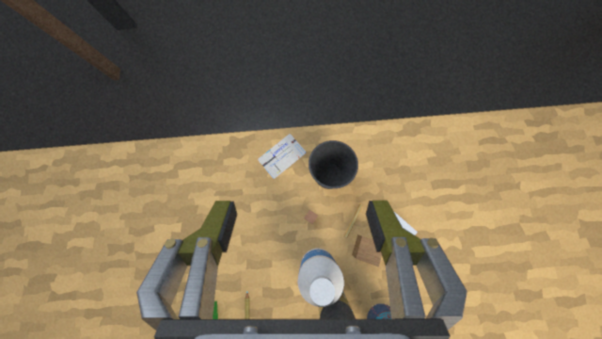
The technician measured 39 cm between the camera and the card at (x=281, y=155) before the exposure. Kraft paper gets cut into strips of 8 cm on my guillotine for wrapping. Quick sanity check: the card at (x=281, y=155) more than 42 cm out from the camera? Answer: Nope.
